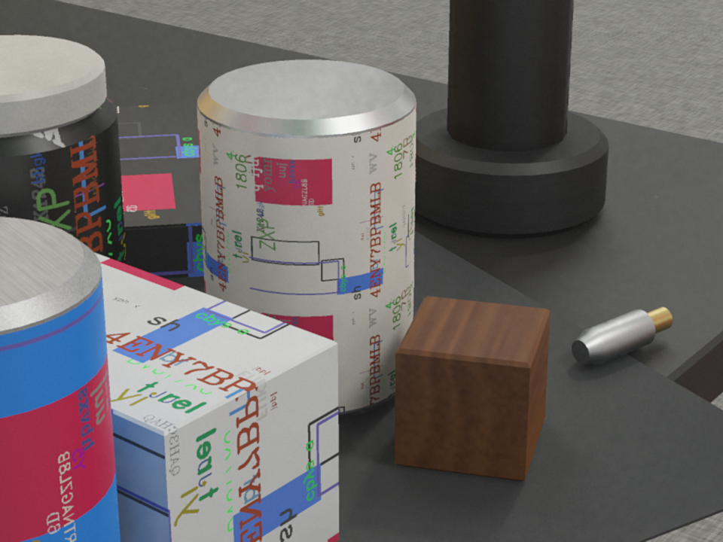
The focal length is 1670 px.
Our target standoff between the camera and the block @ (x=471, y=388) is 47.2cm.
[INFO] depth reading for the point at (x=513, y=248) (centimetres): 72
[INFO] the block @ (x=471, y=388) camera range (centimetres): 53.1
